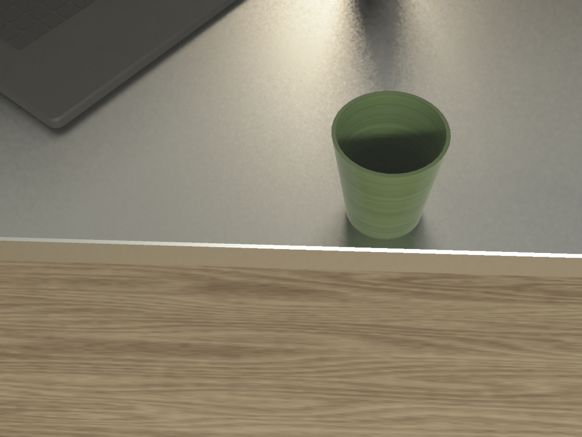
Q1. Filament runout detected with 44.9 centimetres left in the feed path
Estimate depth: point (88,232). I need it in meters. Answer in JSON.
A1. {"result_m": 0.679}

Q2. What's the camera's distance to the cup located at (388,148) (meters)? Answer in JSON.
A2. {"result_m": 0.676}

